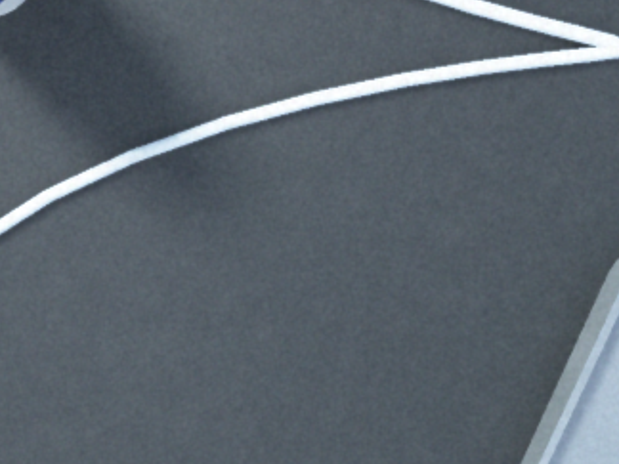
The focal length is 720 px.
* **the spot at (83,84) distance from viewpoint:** 269 mm.
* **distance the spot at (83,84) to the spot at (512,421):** 216 mm.
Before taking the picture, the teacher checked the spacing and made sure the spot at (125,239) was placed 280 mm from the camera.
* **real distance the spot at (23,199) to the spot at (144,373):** 84 mm.
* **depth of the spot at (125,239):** 280 mm.
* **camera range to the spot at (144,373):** 291 mm.
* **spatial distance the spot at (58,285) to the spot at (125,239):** 34 mm.
